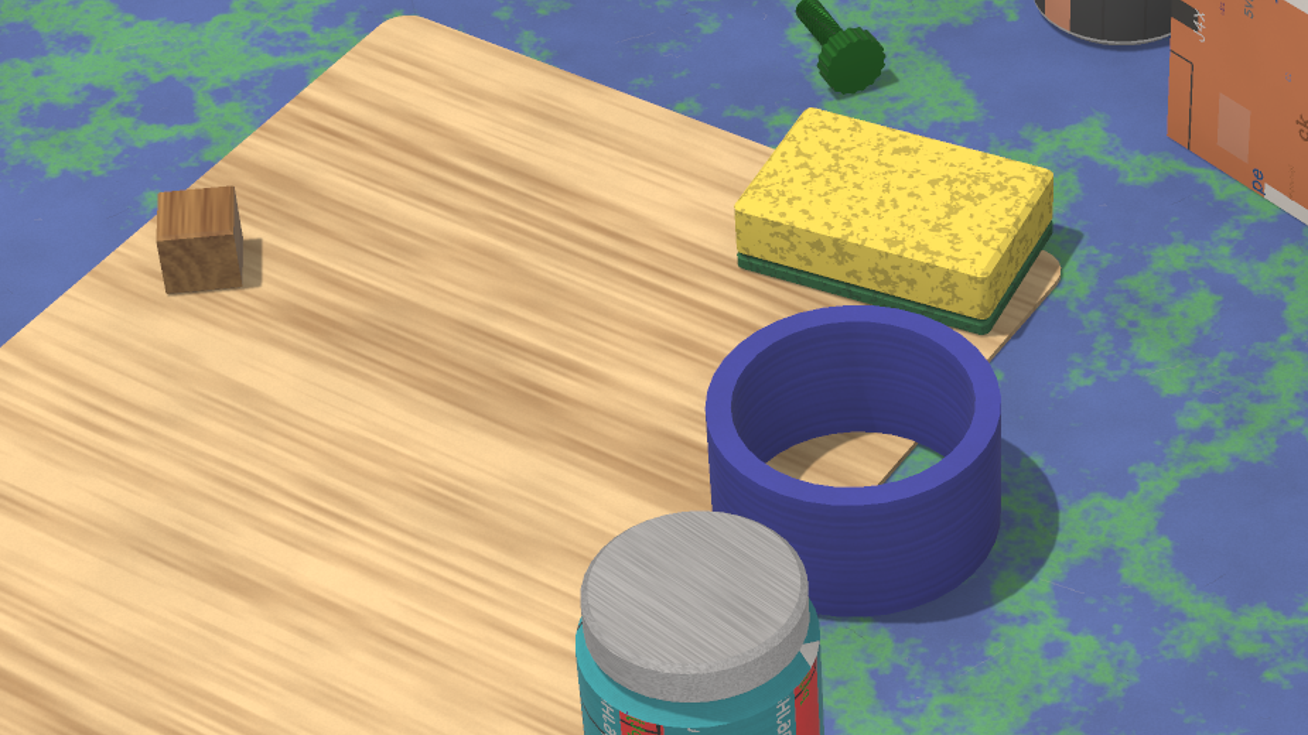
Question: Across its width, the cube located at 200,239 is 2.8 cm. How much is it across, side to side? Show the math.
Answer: Actual span = 2.8 cm (given)
Answer: 2.8 cm
